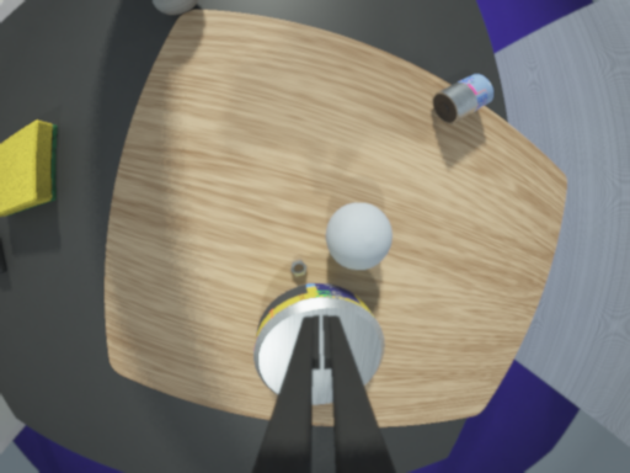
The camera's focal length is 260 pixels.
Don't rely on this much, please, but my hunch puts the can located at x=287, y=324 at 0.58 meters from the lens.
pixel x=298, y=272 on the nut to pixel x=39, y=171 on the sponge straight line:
0.23 meters
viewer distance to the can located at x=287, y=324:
0.14 meters
